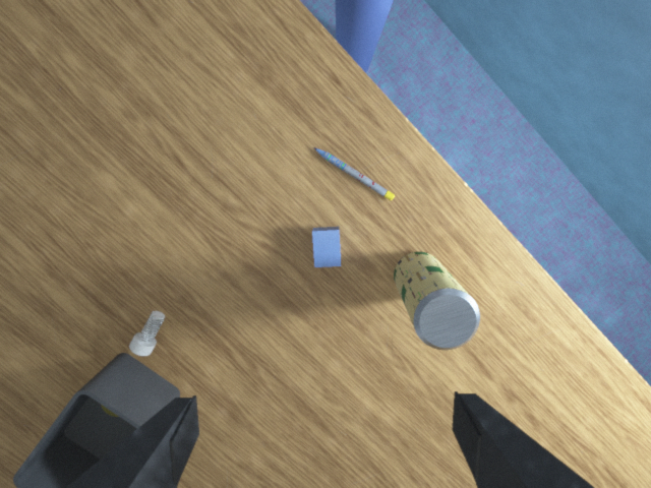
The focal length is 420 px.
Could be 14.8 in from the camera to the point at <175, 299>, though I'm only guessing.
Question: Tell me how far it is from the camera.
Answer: 18.9 in

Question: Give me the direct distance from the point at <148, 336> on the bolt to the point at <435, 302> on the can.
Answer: 12.6 in

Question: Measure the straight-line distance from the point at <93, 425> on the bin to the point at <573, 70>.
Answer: 39 in

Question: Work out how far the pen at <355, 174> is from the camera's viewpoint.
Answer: 17.2 in

